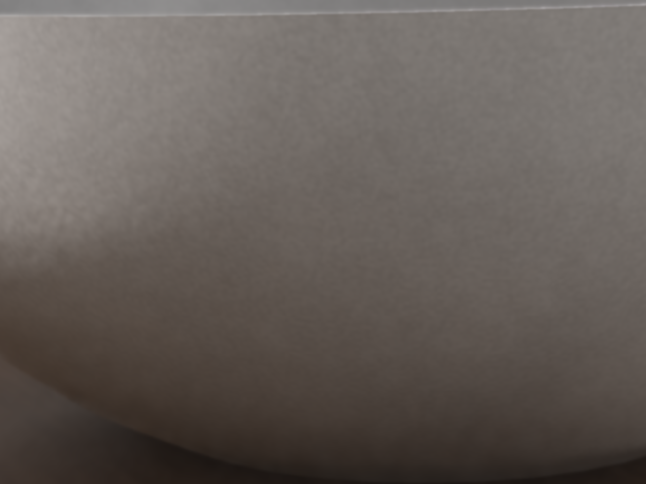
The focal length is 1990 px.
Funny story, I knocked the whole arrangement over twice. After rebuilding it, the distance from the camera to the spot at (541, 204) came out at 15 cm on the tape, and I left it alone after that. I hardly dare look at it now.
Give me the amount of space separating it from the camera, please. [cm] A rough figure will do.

15 cm

